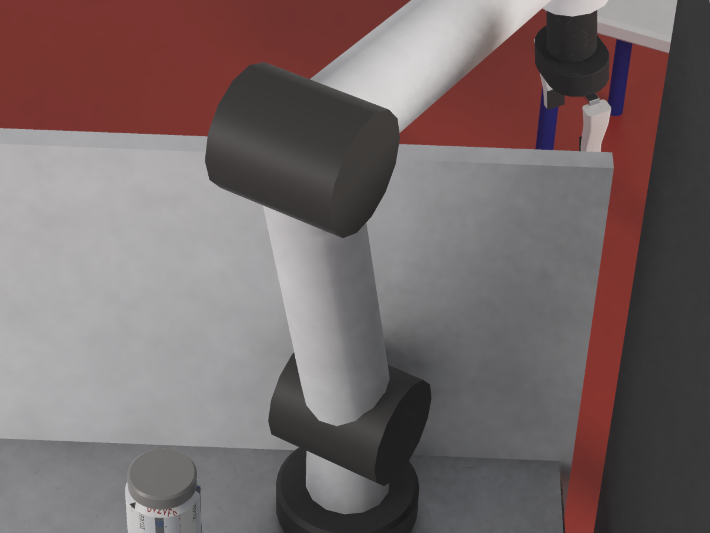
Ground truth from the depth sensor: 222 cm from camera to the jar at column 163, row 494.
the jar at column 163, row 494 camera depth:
222 cm
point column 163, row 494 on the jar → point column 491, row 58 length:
295 cm
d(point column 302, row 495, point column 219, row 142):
62 cm
